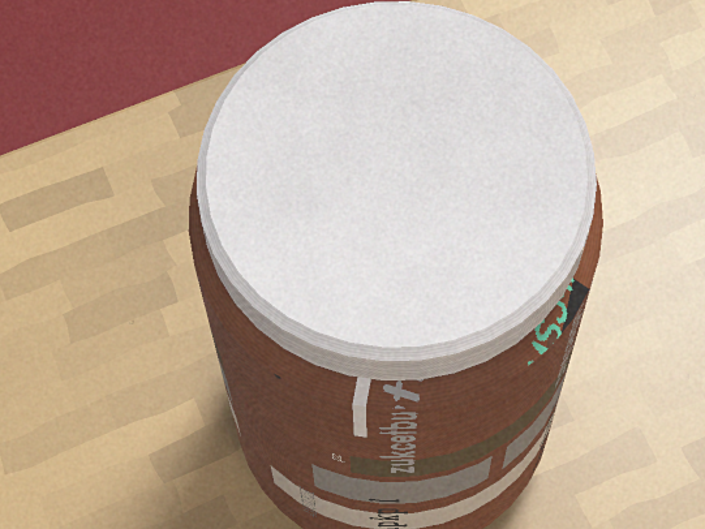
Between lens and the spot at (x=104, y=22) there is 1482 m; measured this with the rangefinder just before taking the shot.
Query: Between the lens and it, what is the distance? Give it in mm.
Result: That 1482 m doesn't fit this picture. I'd estimate 1482 millimeters.
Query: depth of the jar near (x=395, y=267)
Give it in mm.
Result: 328 millimeters
